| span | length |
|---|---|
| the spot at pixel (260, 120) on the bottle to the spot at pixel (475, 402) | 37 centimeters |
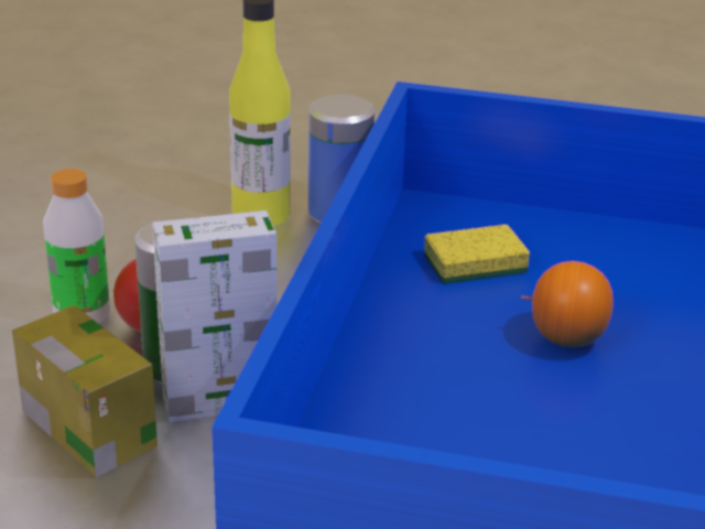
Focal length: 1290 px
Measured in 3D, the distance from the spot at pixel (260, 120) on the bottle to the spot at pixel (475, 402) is 37 centimeters.
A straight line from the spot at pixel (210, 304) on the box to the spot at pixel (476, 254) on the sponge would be 33 centimeters long.
